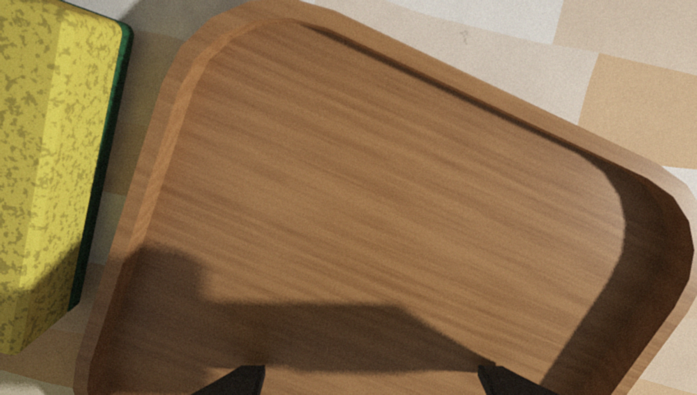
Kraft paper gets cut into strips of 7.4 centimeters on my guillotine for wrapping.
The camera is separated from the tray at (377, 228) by 14 centimeters.
